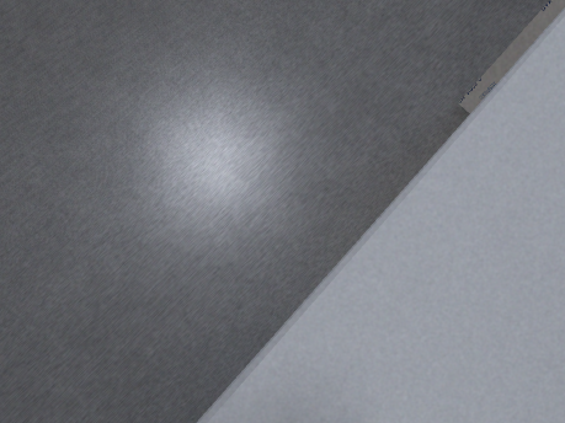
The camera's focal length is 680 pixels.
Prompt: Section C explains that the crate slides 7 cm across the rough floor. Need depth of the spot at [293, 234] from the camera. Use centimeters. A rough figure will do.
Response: 90 cm

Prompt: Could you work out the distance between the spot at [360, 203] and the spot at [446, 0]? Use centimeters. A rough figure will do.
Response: 39 cm

